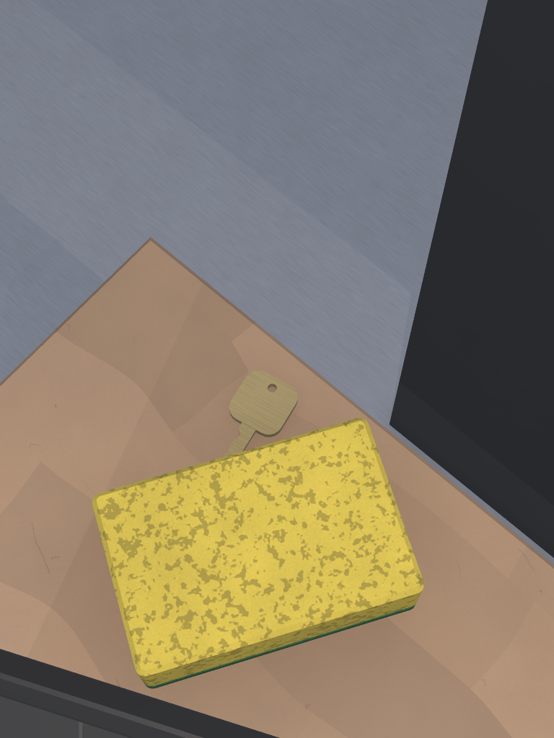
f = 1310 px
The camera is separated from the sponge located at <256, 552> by 50.4 cm.
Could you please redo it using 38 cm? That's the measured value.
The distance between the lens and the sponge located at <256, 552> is 38 cm.
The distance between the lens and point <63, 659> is 39.6 cm.
